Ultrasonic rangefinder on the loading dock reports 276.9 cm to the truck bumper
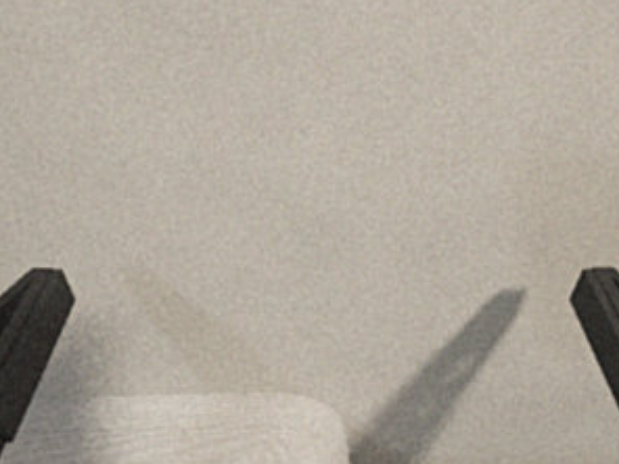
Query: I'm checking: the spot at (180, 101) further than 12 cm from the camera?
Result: no
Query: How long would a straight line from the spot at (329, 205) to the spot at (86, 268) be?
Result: 5.6 cm
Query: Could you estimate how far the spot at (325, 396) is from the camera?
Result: 15 cm
